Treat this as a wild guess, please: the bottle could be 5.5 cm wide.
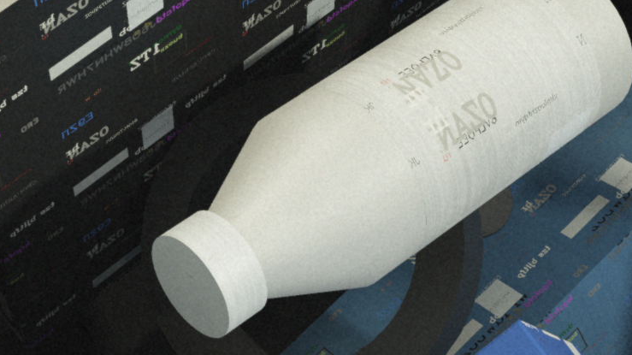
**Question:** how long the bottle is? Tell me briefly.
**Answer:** It's about 15.3 cm long.

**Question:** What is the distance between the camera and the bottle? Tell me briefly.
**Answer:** It's about 42.1 cm away.

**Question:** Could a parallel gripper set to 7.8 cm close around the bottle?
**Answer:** Yes.

